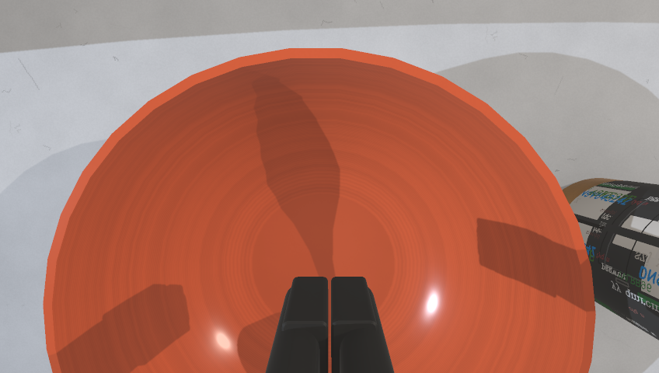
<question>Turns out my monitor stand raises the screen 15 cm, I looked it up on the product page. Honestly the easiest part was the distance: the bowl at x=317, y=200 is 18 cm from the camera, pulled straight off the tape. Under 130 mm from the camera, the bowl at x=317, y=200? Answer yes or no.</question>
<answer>No.</answer>
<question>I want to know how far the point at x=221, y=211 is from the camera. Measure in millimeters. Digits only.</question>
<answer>172</answer>
